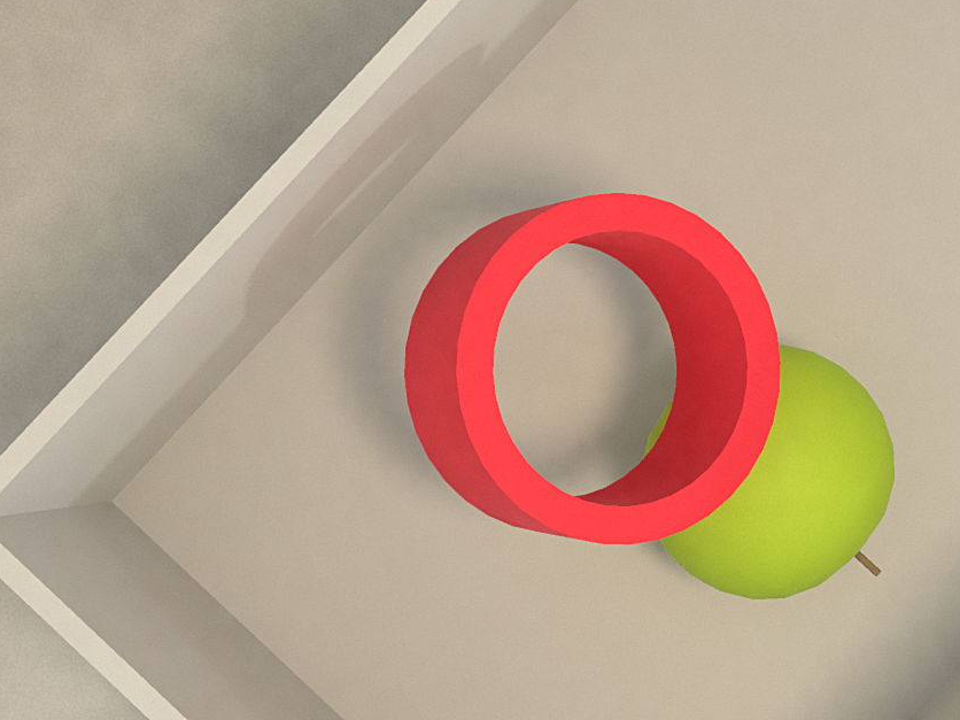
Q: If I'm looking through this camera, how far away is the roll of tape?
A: 59 centimeters
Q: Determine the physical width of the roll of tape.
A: 10.7 centimeters
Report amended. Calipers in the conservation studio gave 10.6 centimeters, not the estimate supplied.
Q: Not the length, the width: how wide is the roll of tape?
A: 10.6 centimeters
